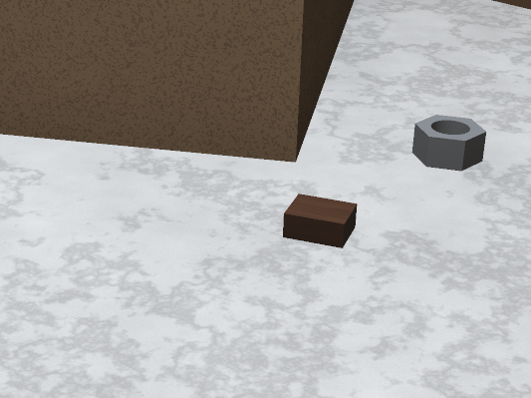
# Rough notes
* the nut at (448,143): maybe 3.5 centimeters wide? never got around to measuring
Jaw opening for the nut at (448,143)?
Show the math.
Depth ≈ 59.1 cm
Edge pixels: (414, 138), (483, 146)
Size in pixels = √((483 − 414)² + (146 − 138)²) = 69 px
Focal length ≈ 1140 px
Physical size = depth × size in pixels ÷ focal length = 59.1 × 69 ÷ 1140 = 3.6 cm
